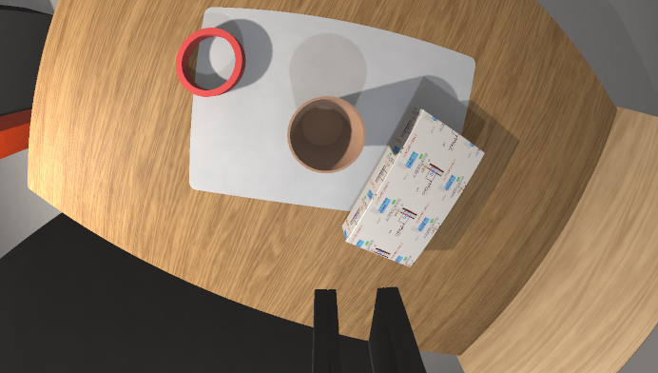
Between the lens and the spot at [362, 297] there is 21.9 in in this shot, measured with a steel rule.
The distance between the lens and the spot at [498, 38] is 15.5 in.
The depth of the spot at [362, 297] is 21.9 in.
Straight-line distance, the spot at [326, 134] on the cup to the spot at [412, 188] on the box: 6.1 in.
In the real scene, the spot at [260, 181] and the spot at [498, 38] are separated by 19.2 in, point to point.
